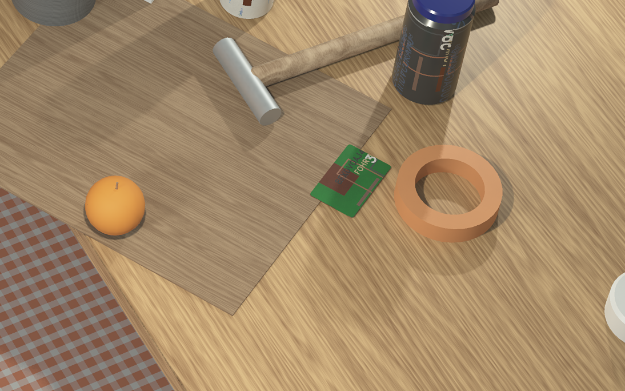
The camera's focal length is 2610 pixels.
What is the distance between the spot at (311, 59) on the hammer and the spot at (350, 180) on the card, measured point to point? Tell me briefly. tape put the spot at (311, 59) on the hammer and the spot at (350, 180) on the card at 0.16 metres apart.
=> You said it's 0.16 metres.
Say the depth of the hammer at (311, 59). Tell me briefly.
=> 2.93 metres.
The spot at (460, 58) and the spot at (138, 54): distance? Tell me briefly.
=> It comes to 0.36 metres.
